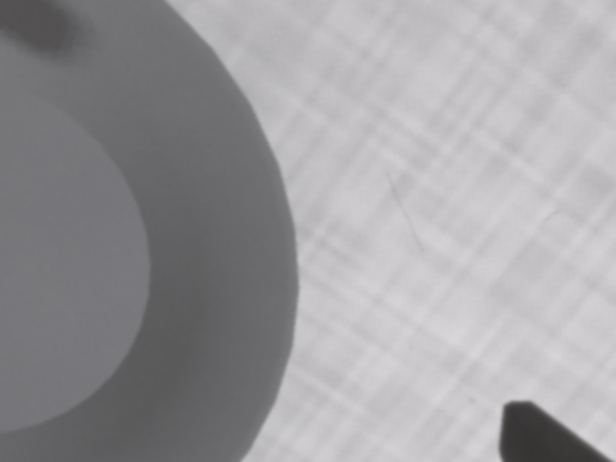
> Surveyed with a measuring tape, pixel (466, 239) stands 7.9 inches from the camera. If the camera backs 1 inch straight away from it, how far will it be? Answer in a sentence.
It works out to 8.9 inches.
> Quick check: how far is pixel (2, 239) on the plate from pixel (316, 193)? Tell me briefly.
Straight line: 3 inches.
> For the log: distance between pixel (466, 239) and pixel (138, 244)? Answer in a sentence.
I get 3.1 inches.
